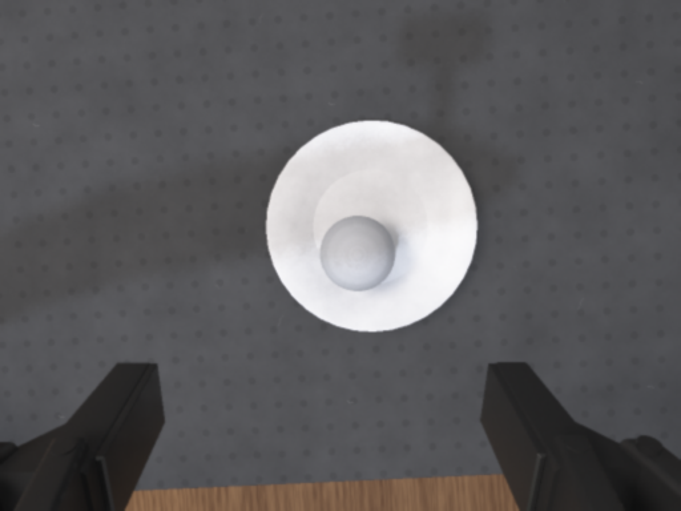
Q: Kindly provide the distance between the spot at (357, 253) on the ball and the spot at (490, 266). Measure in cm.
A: 14.8 centimeters
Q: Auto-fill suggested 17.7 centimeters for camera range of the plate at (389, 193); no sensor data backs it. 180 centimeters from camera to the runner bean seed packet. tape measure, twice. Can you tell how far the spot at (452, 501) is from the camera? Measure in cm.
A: 110.7 centimeters
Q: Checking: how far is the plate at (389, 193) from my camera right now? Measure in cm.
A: 46.9 centimeters
